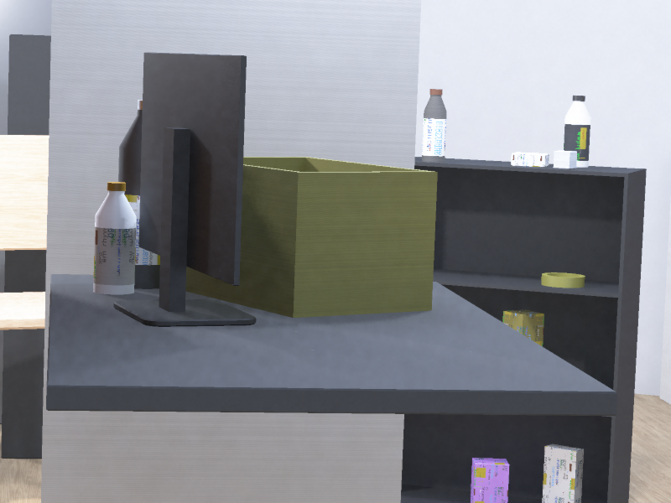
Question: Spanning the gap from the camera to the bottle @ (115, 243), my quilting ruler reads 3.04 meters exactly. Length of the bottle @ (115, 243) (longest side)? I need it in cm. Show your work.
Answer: Depth ≈ 304.0 cm (as stated)
Edges: (113, 294), (116, 182)
Span in the image = √((116 - 113)² + (294 - 182)²) = 112 px
Focal length ≈ 1890 px
Actual span = depth × span in the image / focal length = 304.0 × 112 / 1890 = 18.0 cm
